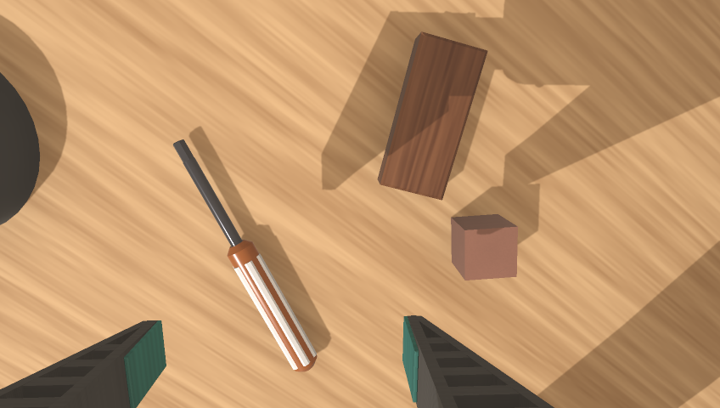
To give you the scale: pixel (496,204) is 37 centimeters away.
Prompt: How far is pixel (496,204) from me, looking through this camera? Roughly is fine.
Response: That's 37 centimeters.

